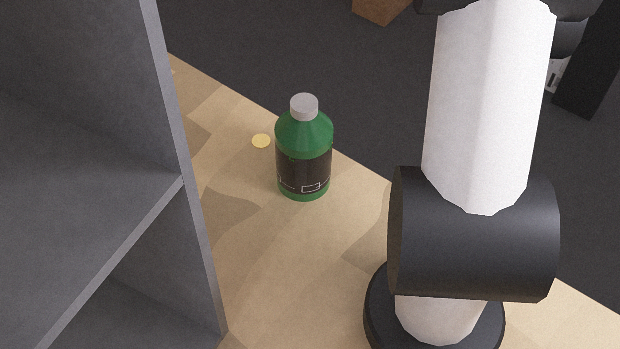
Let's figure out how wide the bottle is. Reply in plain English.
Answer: I'd say 63 millimetres.
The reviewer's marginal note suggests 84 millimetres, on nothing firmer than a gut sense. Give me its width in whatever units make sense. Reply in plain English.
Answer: 63 millimetres
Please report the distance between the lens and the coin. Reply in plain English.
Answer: About 791 millimetres.
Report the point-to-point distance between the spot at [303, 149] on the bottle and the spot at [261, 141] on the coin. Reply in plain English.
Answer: I get 143 millimetres.
